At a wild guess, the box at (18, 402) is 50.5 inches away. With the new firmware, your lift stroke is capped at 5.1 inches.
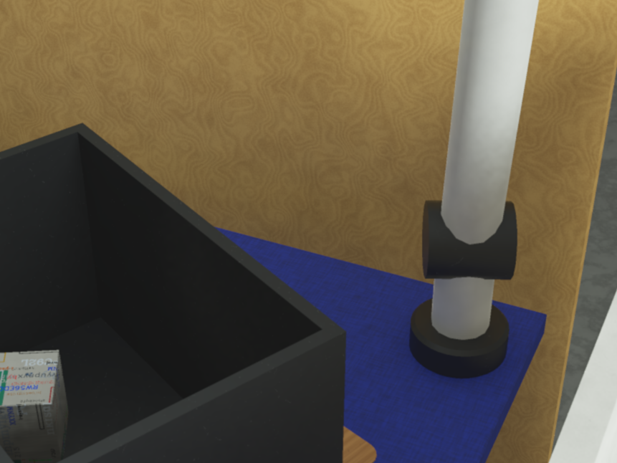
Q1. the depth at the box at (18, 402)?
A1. It's about 39.2 inches away.

